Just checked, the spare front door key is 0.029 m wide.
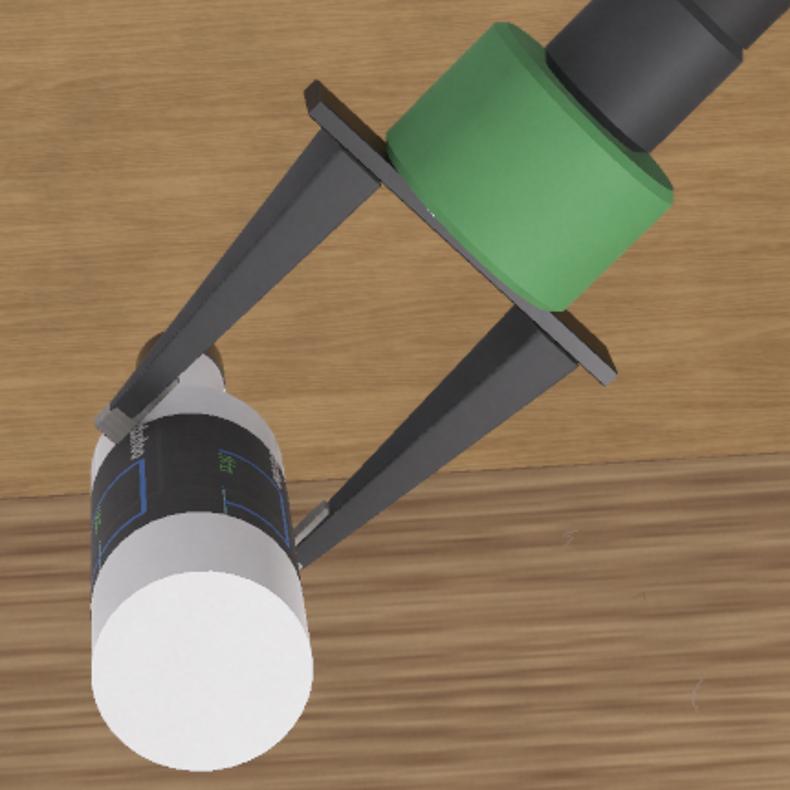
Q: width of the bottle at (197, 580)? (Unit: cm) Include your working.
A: Distance ≈ 87.6 cm
Endpoints: (92, 575), (294, 545)
Apparent size = √((294 − 92)² + (575 − 545)²) = 204 px
Focal length ≈ 3130 px
Real size = distance × apparent size / focal length = 87.6 × 204 / 3130 = 5.7 cm
